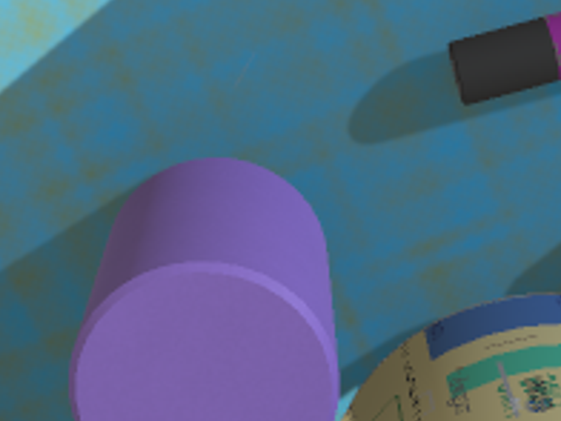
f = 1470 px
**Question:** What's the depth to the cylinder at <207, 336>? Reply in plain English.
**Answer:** Measured from the camera, the cylinder at <207, 336> is 199 mm away.

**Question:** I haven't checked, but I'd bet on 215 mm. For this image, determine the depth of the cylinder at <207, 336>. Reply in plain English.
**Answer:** The camera sees the cylinder at <207, 336> at a depth of 199 mm.

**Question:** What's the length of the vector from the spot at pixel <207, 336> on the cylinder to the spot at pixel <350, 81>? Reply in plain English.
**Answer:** The spot at pixel <207, 336> on the cylinder and the spot at pixel <350, 81> are 60 mm apart.

